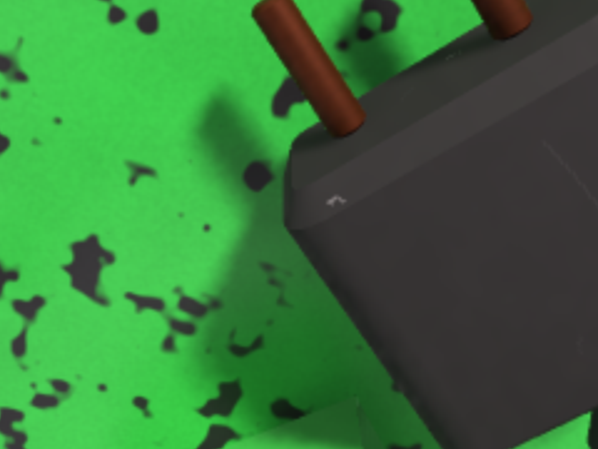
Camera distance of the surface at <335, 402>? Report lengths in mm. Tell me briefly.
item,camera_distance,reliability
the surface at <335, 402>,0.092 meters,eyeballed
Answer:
The surface at <335, 402> sits about 120 millimetres away.
